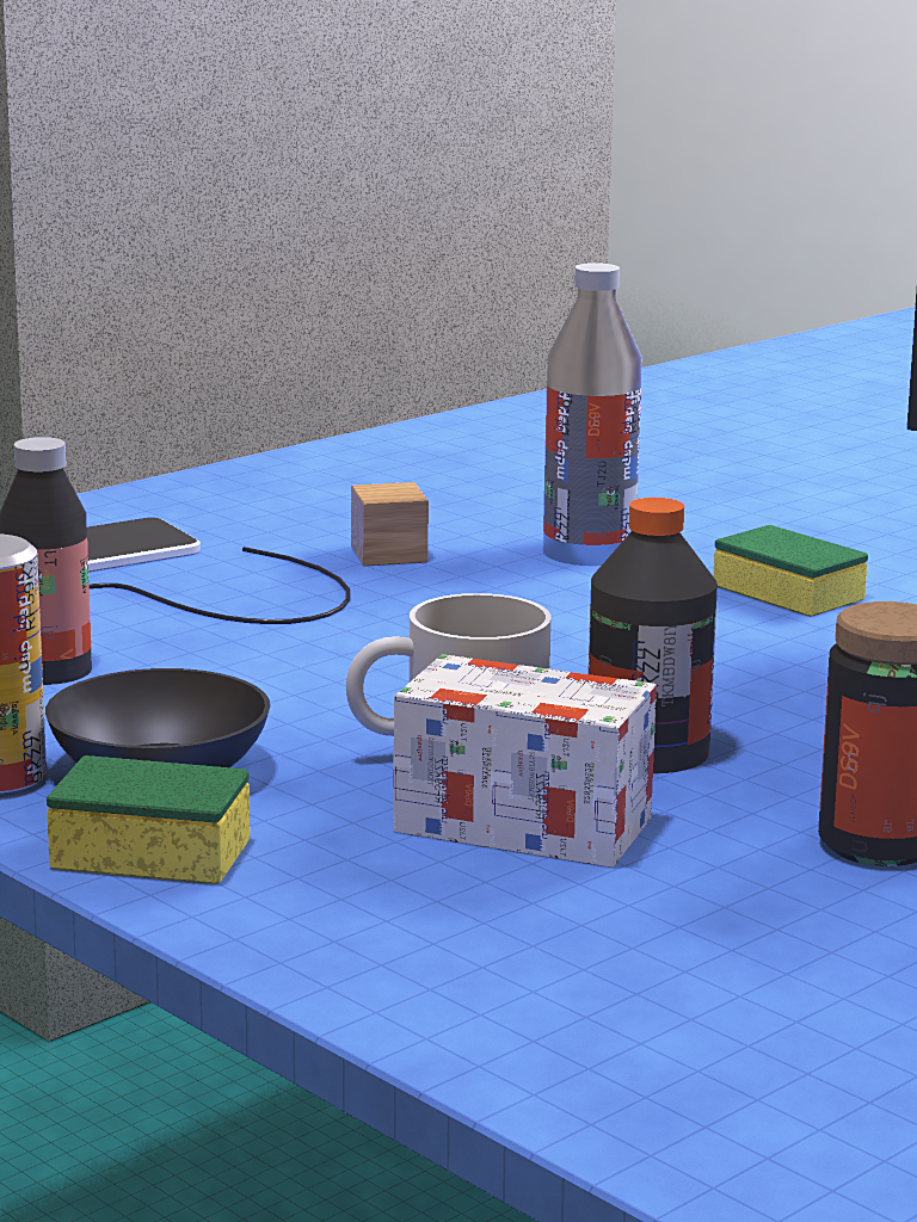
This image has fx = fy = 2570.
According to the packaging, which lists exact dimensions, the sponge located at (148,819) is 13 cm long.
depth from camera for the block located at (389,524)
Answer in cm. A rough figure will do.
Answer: 221
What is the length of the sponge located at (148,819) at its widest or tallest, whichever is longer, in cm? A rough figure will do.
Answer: 13
